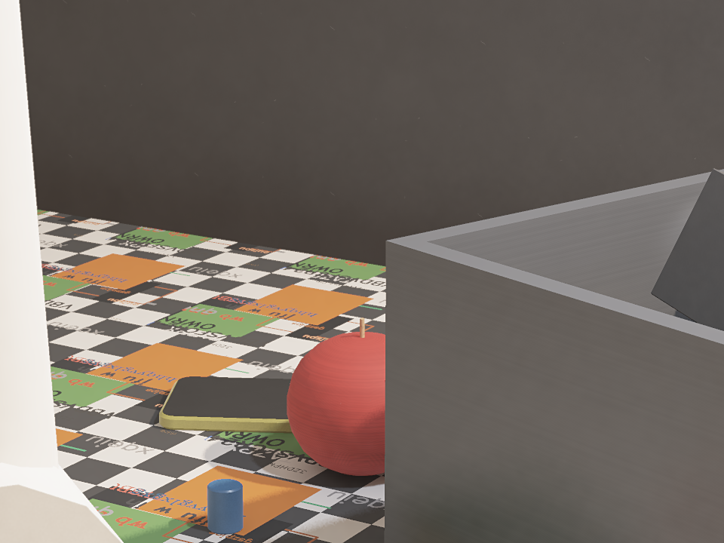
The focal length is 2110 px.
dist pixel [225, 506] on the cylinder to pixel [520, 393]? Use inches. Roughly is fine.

9 inches.

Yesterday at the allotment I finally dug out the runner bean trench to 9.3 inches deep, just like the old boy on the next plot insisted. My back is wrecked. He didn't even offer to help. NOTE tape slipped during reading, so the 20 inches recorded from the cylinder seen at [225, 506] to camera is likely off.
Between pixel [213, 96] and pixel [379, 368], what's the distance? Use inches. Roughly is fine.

24 inches.

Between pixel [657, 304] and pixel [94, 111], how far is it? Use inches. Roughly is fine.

32 inches.

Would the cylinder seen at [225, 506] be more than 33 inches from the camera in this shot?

Yes.

